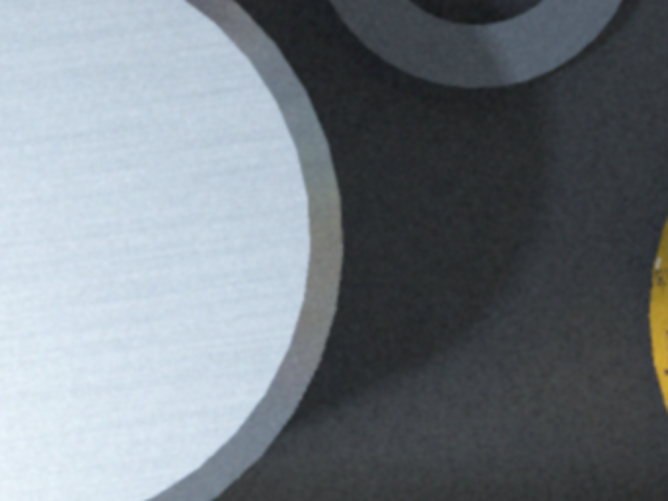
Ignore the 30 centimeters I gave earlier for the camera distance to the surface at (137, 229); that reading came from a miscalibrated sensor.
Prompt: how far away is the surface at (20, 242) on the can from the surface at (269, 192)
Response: Roughly 2.9 centimeters

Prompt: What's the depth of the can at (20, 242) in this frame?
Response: Roughly 24.7 centimeters

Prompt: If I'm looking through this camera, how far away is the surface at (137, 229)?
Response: Roughly 24.8 centimeters

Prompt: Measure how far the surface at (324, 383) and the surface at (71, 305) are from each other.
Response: Roughly 11.6 centimeters

